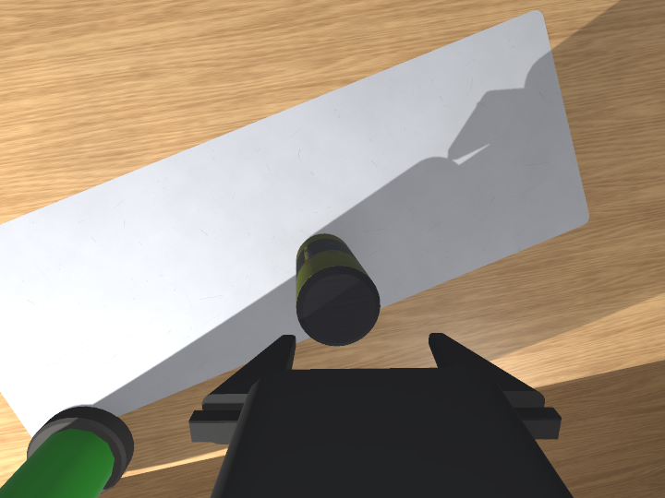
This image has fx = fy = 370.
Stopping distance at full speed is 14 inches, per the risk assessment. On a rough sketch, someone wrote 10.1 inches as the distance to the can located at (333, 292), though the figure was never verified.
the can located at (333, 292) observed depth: 8.8 inches
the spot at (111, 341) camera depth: 13.9 inches
